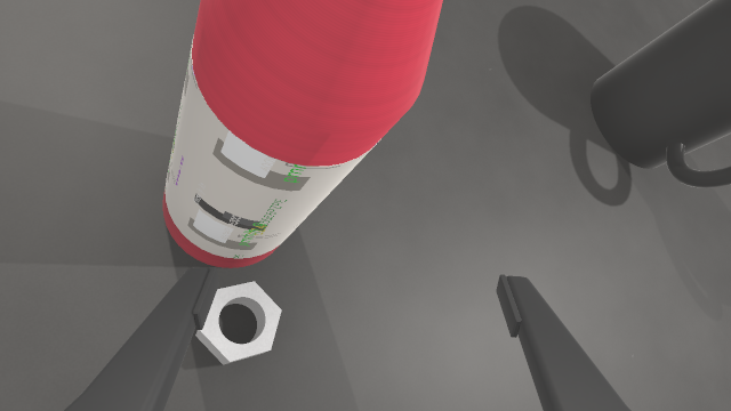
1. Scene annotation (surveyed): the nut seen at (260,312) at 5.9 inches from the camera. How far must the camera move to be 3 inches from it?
That comes to 2.9 inches.
